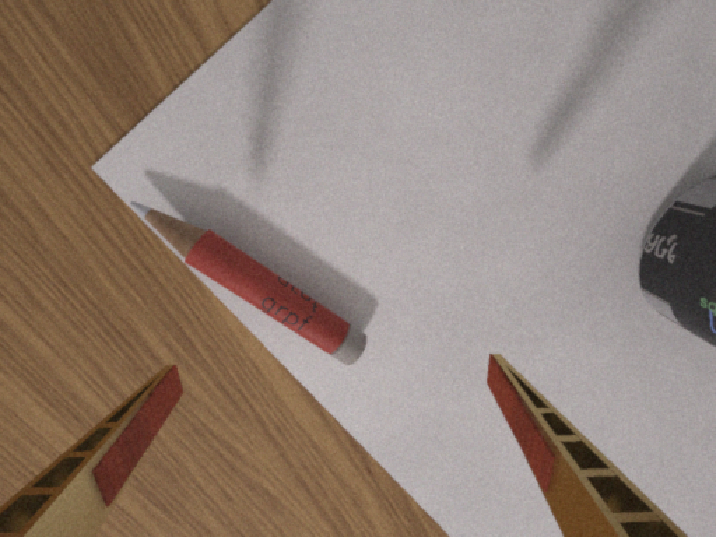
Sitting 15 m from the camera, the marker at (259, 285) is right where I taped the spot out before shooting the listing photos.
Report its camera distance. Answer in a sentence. 15 m can't be right. It looks like about 15 centimeters.
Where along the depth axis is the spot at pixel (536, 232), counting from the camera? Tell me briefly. Around 16.1 centimeters.
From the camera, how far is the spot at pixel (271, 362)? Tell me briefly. Estimated at 18.7 centimeters.
